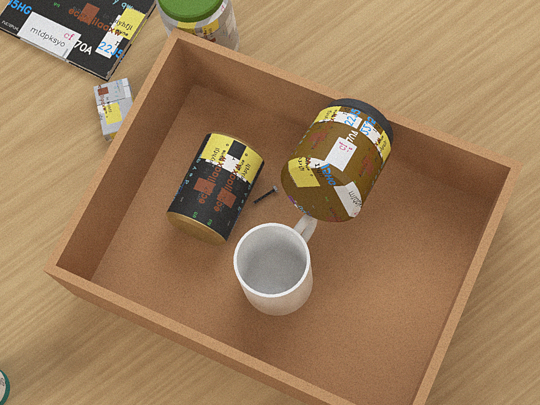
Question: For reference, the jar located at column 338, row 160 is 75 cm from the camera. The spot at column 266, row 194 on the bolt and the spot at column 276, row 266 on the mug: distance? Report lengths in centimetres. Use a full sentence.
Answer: The straight-line distance between the spot at column 266, row 194 on the bolt and the spot at column 276, row 266 on the mug is 7.1 cm.

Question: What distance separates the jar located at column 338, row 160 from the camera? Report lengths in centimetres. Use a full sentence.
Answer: The jar located at column 338, row 160 sits 75 cm from the camera.

